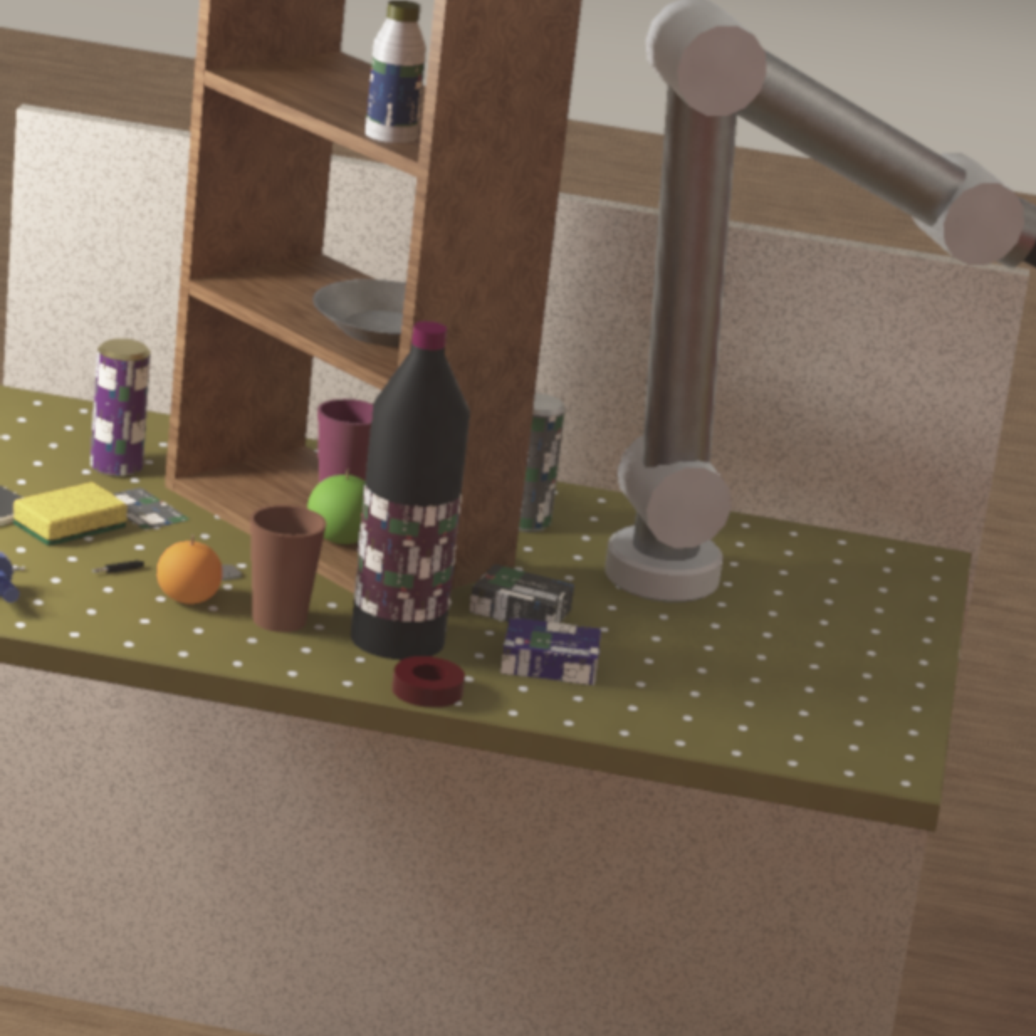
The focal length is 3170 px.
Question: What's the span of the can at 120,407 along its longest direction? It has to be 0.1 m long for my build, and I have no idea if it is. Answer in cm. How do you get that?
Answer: Distance from the camera ~ 318.4 cm
Edges: (115, 475), (125, 340)
Apparent size = sqrt((125 - 115)**2 + (475 - 340)**2) = 135 px
Actual size = distance from the camera * apparent size / focal length = 318.4 * 135 / 3170 = 13.6 cm
